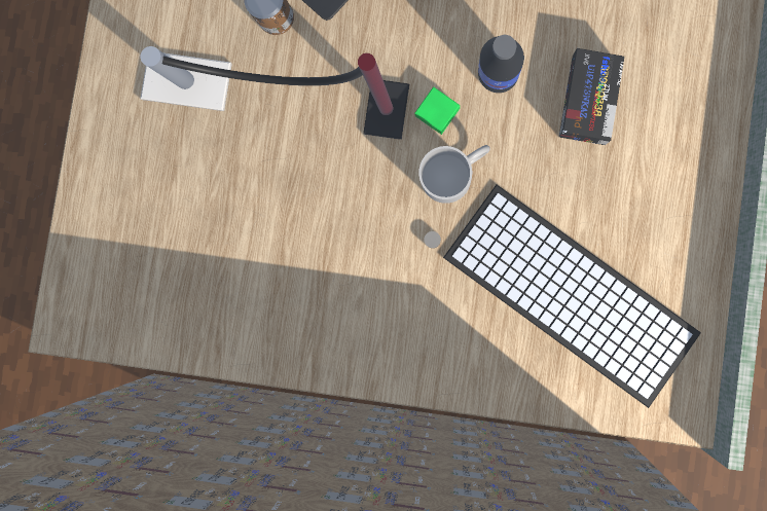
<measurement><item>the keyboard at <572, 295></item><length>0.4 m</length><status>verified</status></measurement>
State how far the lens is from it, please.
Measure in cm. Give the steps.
Physical size = 40.0 cm (as stated)
Opposite edges: (469, 221), (674, 369)
Apparent size = sqrt((674 - 469)**2 + (369 - 221)**2) = 253 px
Focal length ~ 1300 px
Depth = focal length * physical size / apparent size = 1300 * 40.0 / 253 = 205.5 cm
